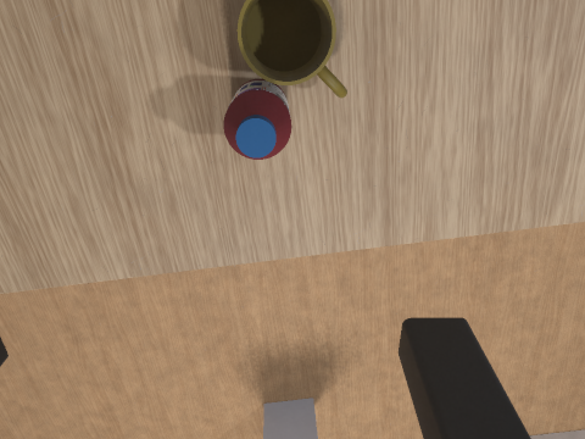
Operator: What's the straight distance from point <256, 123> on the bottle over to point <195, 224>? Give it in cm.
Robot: About 20.6 cm, straight-line.
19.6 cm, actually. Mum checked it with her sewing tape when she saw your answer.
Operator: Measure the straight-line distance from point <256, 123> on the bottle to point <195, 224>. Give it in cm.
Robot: Straight line: 19.6 cm.
